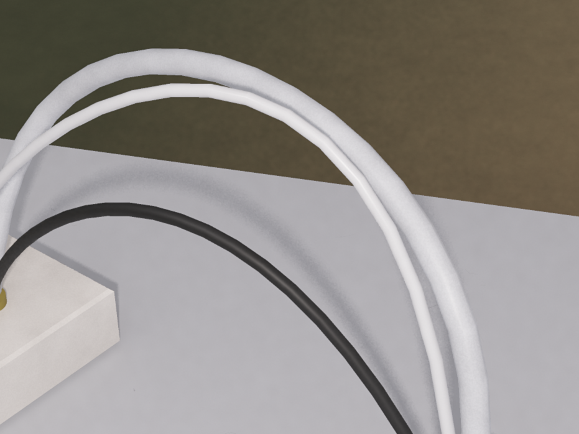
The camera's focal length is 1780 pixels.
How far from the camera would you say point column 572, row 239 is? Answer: About 40.6 in.
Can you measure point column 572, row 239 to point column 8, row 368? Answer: Somewhere around 13.3 in.
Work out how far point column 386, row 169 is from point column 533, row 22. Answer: Somewhere around 86.1 in.
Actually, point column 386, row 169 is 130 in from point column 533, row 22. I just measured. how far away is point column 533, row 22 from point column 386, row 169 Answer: 130 in
